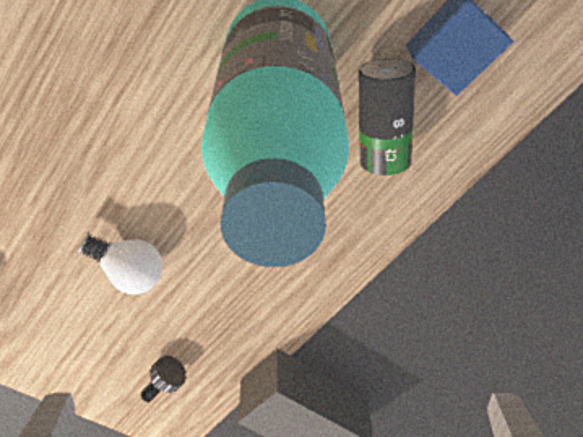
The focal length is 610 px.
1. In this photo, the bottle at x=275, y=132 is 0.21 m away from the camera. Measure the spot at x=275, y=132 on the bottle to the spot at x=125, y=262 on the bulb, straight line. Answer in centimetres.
20.4 centimeters.
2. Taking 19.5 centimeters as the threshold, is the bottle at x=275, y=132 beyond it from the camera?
Yes.
